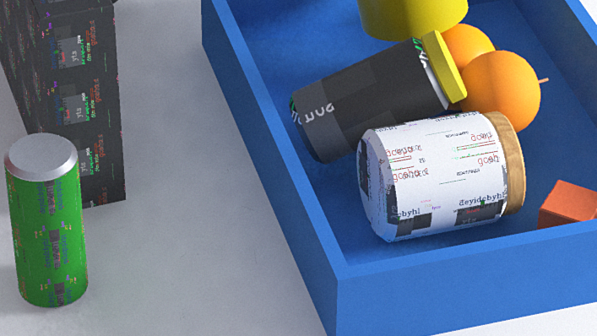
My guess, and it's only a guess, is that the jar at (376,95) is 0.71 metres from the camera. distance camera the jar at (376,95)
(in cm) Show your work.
Actual span: about 13.4 cm
Edges: (299, 133), (453, 61)
Span in the image = sqrt((453 - 299)^2 + (133 - 61)^2) = 170 px
Focal length: about 1920 px
Depth = focal length * actual span / span in the image = 1920 * 13.4 / 170 = 151.3 cm
